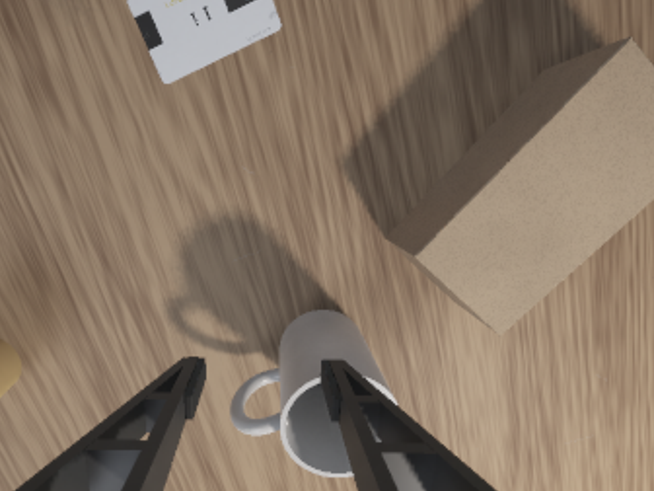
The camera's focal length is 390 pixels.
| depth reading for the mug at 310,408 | 28 cm |
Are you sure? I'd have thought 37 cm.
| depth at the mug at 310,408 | 28 cm |
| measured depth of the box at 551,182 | 24 cm |
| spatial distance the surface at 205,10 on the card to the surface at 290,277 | 19 cm |
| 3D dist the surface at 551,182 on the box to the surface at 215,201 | 21 cm |
